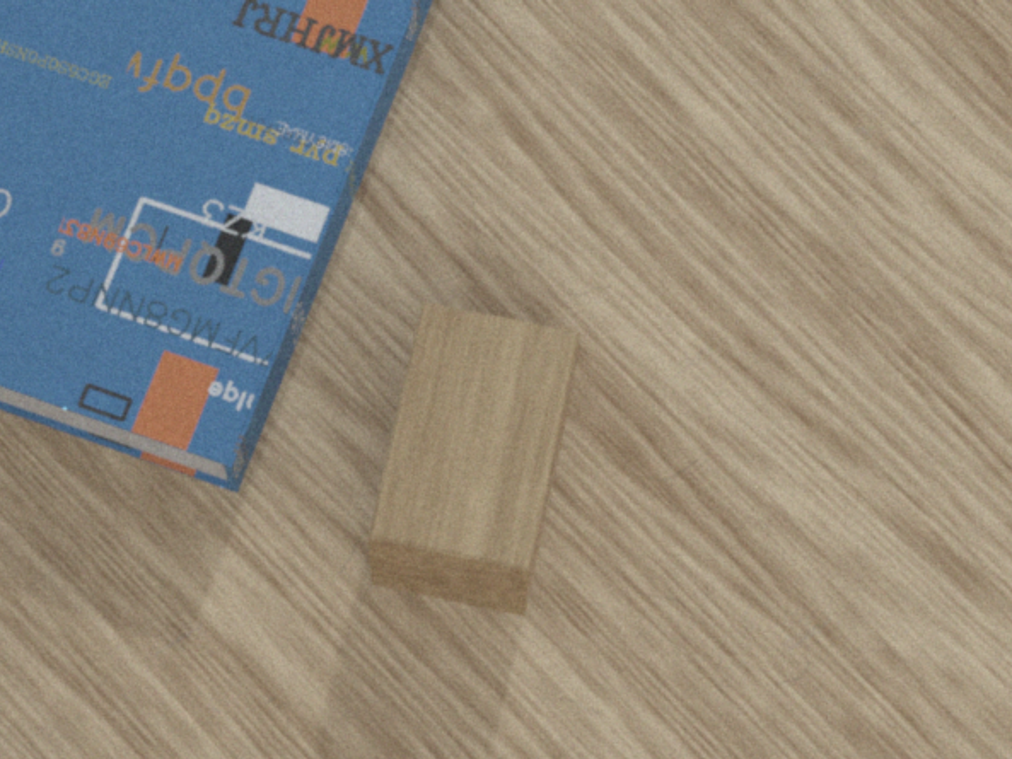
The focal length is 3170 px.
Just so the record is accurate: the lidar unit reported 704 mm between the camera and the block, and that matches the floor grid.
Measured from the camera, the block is 704 mm away.
